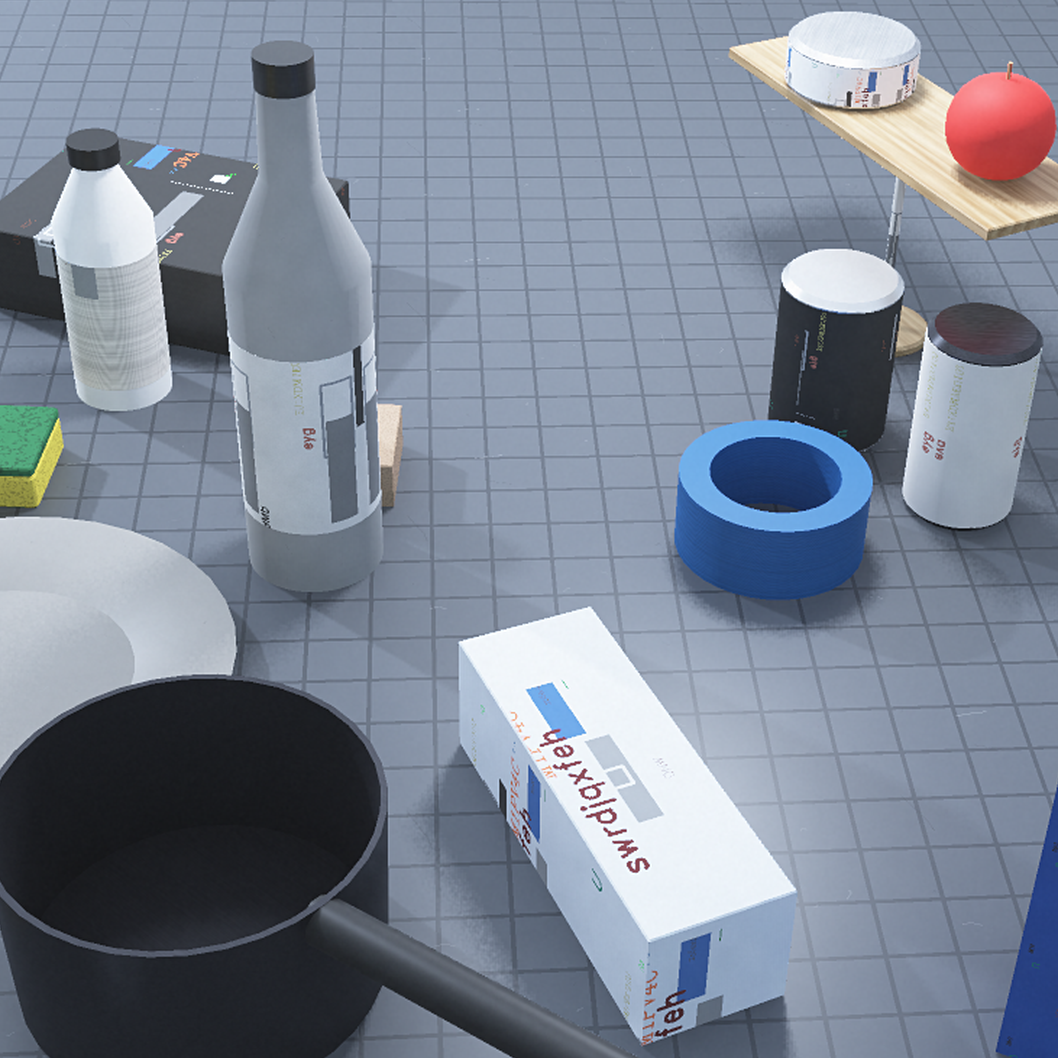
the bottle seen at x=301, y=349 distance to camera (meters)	1.03
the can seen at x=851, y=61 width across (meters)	0.08
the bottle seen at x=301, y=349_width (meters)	0.07
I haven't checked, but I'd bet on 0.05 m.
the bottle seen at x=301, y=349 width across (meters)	0.07
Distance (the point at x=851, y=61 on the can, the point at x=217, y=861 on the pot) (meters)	0.64
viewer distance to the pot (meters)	0.95
